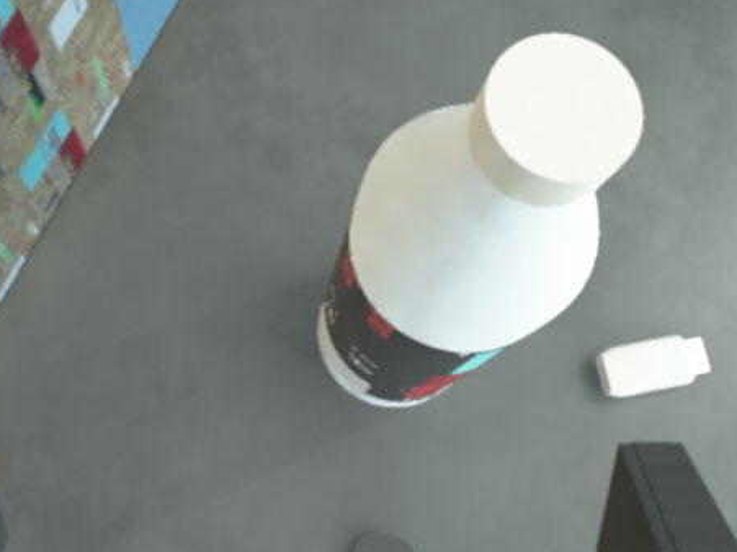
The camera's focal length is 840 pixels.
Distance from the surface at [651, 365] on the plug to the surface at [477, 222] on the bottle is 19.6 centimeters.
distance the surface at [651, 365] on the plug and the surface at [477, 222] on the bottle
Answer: 19.6 centimeters
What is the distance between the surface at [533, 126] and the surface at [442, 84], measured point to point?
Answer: 23.1 centimeters
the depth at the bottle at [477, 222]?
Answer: 17.8 centimeters
